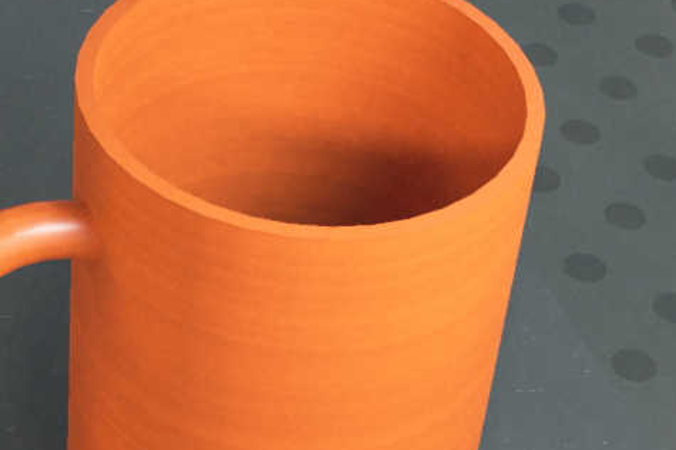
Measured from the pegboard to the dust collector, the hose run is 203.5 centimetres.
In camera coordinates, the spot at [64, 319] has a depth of 47.8 centimetres.
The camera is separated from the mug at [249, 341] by 35 centimetres.
